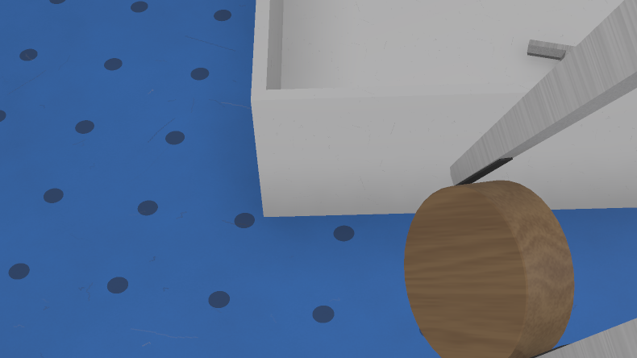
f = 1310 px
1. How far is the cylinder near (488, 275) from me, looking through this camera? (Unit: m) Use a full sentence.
The z-distance from the camera to the cylinder near (488, 275) is 0.418 m.
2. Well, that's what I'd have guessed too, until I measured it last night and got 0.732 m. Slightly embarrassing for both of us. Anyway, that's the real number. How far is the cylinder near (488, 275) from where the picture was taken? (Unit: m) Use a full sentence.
Relative to the camera, the cylinder near (488, 275) sits at a depth of 0.732 m.
